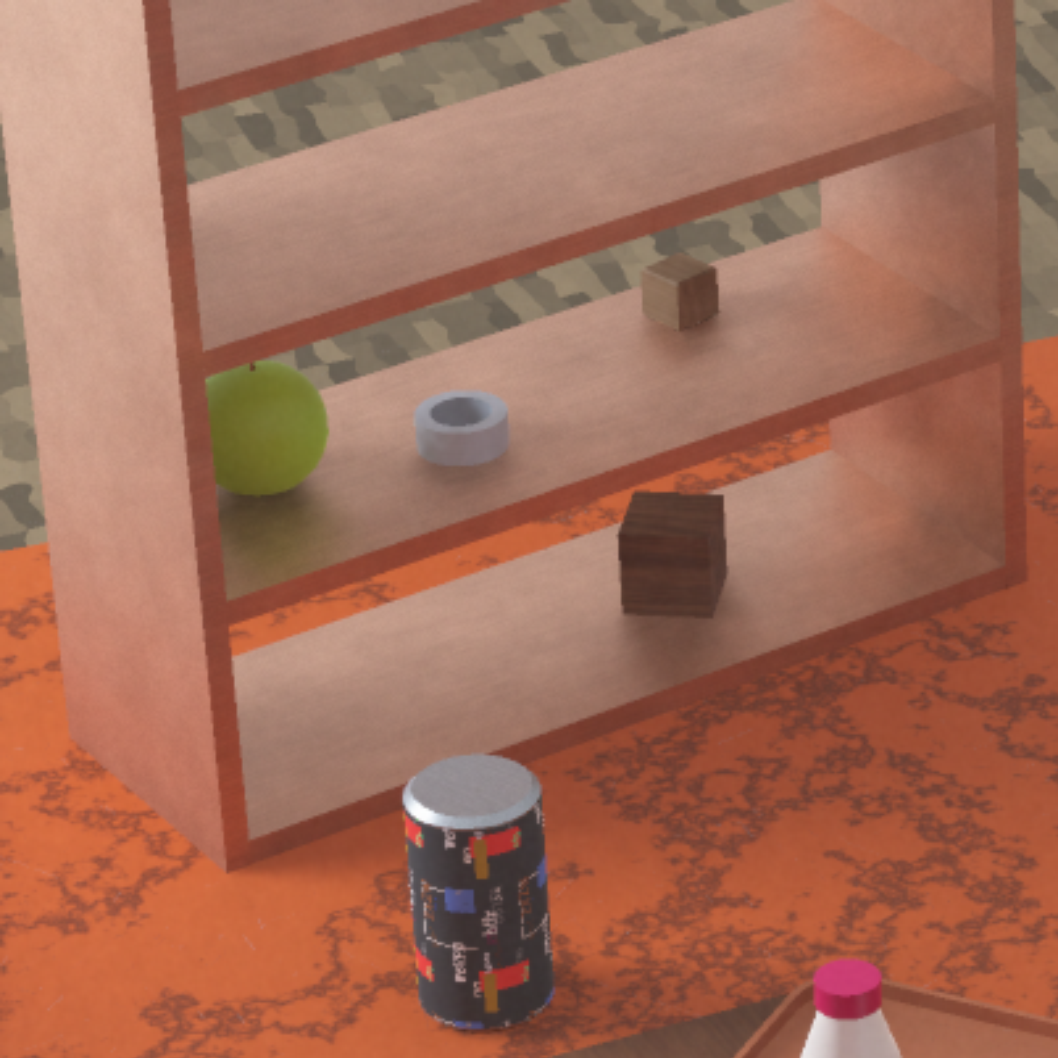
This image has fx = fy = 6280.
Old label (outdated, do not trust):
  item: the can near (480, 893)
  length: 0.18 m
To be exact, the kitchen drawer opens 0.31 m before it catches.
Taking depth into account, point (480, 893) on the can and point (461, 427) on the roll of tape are 0.32 m apart.
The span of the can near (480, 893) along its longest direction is 0.13 m.
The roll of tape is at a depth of 3.21 m.
